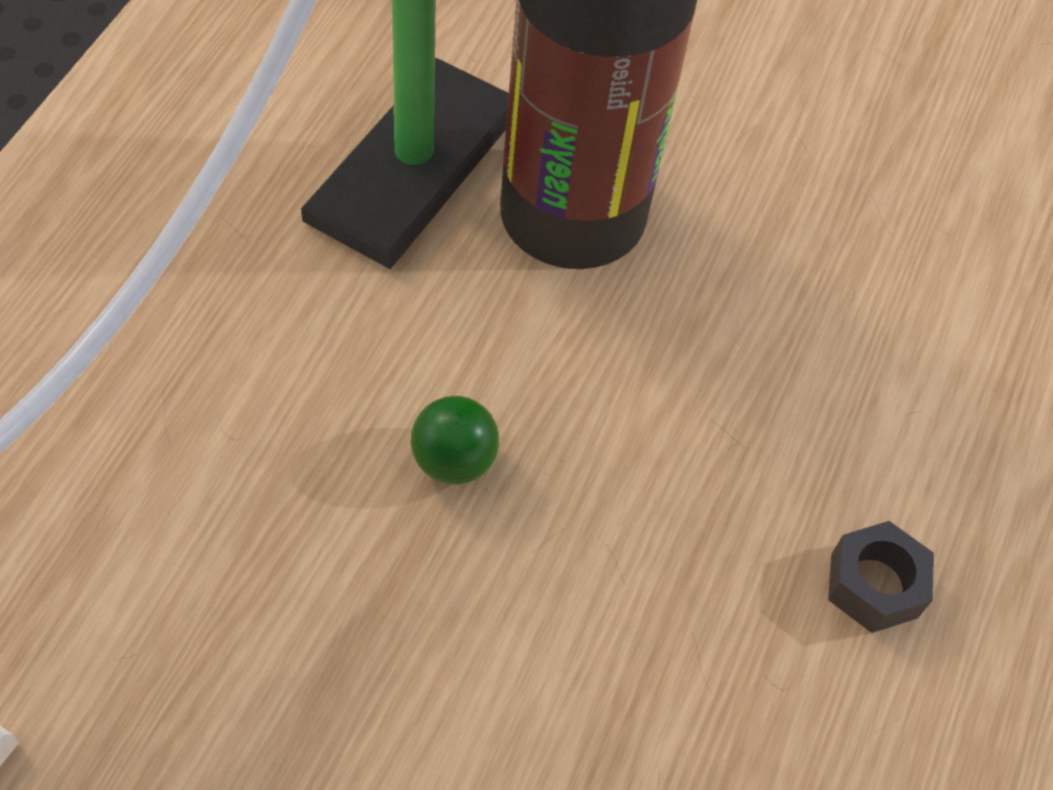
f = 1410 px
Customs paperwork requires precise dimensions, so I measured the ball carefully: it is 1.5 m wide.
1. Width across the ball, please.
About 1.5 in, going by the photo. Is 1.5 m a typo?
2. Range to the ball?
23.9 in
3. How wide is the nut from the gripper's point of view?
1.7 in
